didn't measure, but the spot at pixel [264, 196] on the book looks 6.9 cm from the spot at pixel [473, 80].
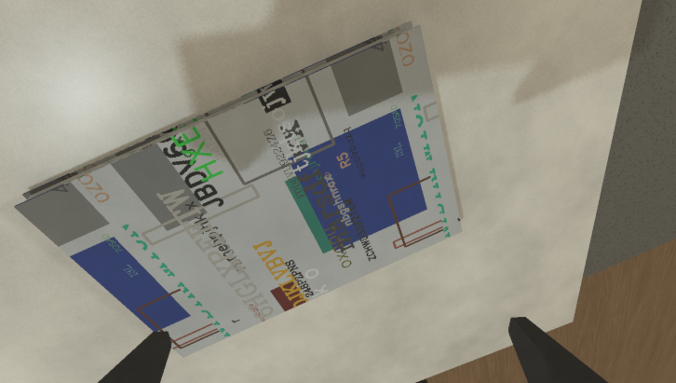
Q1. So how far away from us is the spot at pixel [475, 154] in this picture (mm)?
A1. around 213 mm

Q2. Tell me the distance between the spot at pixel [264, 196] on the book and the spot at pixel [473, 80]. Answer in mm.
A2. around 110 mm

